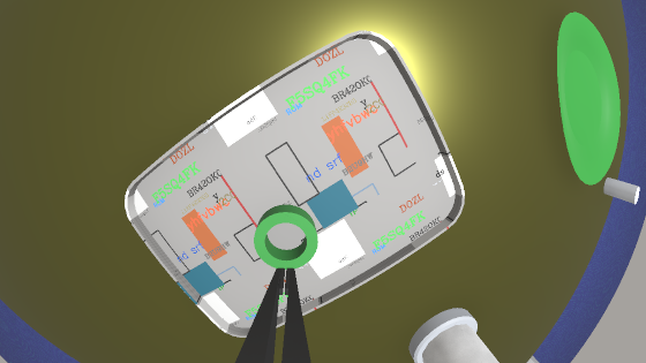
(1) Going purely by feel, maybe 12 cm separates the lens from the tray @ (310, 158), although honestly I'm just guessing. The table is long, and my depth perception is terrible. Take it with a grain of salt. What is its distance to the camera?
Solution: Approximately 20 cm
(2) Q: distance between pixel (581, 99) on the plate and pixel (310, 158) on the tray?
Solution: Approximately 38 cm
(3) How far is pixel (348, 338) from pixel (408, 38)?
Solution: Approximately 30 cm
